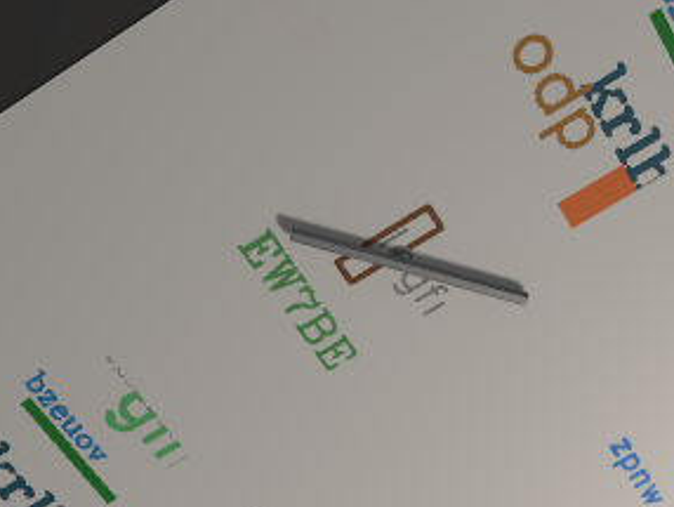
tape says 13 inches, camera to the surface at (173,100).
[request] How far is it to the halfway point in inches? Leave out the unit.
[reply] 6.5
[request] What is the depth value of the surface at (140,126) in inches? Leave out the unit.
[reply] 13.1
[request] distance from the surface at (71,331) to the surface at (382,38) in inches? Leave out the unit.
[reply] 4.8
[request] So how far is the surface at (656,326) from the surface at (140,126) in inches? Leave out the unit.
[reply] 6.3
